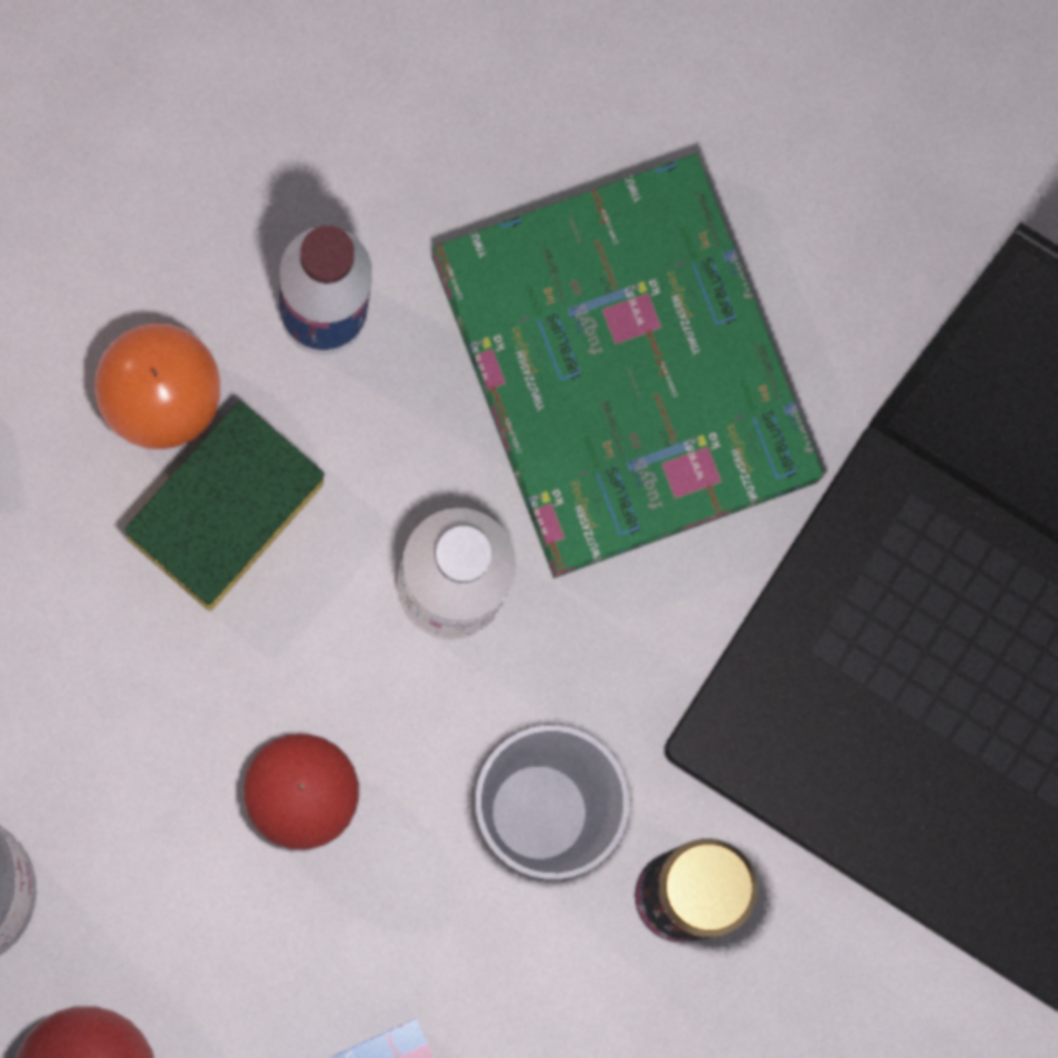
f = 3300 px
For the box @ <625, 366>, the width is 0.17 m.
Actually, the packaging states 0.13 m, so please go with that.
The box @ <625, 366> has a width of 0.13 m.
